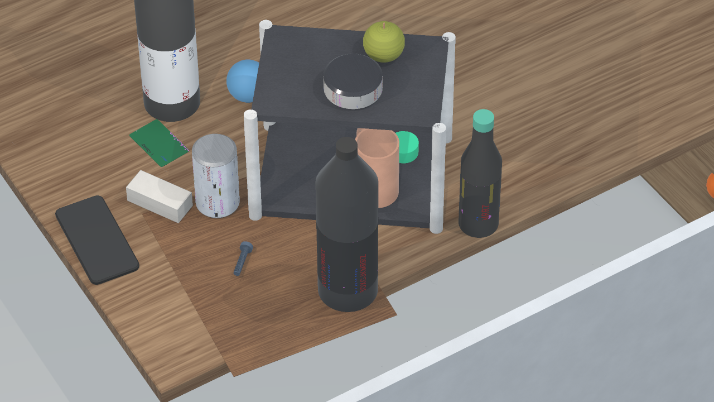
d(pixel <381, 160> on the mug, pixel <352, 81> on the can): 0.15 m
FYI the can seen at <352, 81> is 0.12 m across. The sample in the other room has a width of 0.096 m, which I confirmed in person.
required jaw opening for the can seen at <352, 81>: 0.12 m
